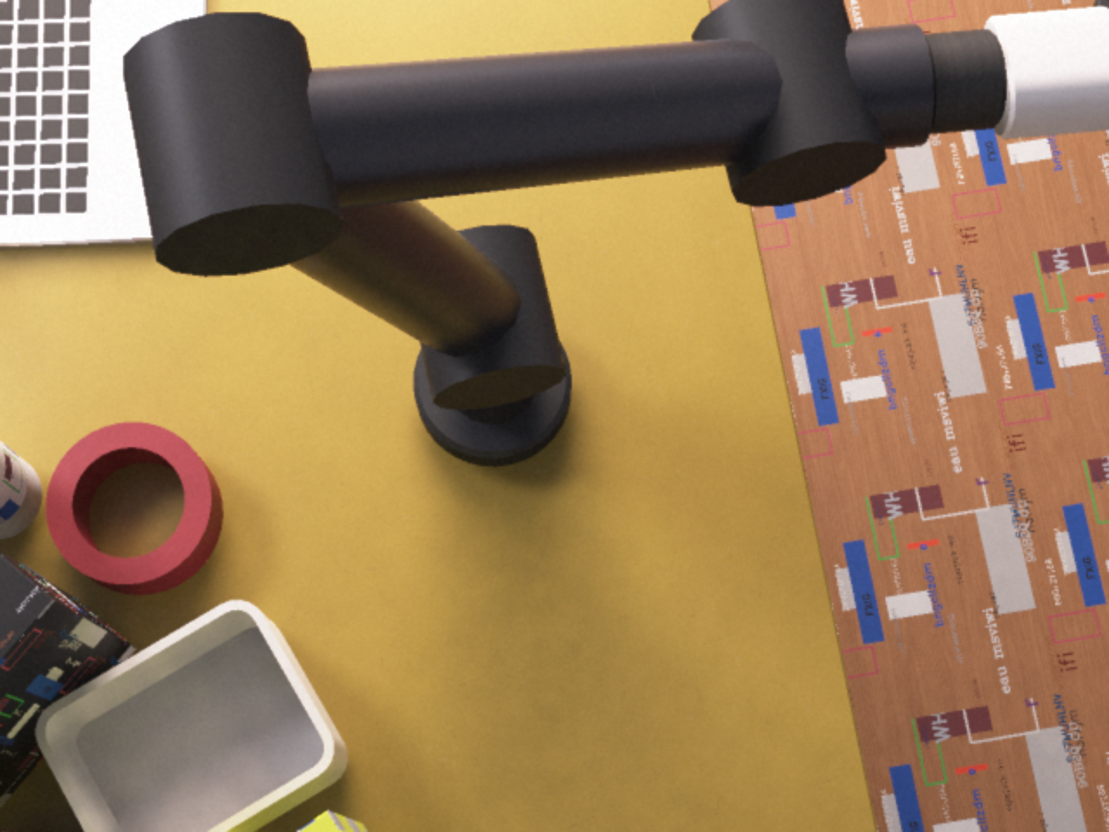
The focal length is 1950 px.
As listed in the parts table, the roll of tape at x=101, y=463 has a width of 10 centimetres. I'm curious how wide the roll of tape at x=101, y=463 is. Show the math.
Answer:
Physical size ≈ 10.0 cm (as stated)
So the width is 10.0 cm.
